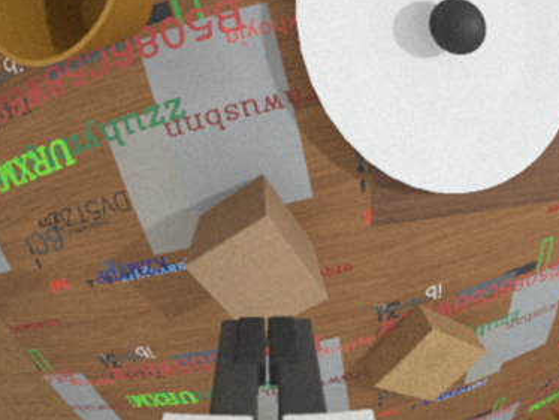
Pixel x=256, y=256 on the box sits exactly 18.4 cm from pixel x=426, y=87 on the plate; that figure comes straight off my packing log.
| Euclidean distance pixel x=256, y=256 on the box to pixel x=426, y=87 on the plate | 18.4 cm. |
